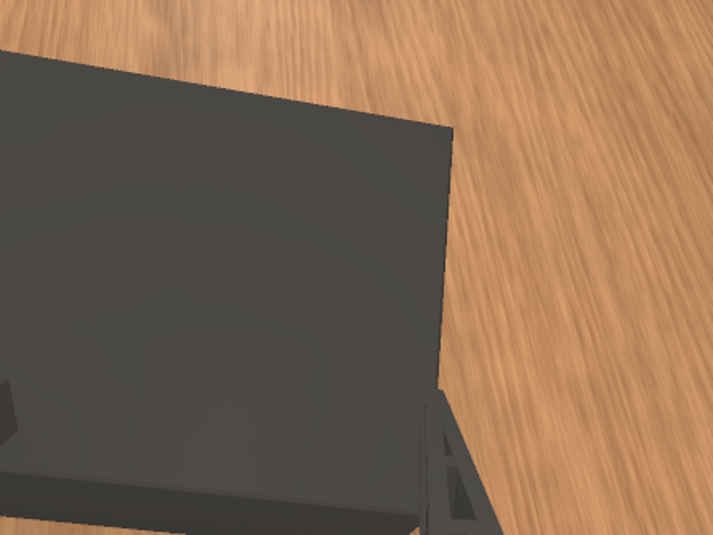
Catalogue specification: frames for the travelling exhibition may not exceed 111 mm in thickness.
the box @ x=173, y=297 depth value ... 167 mm
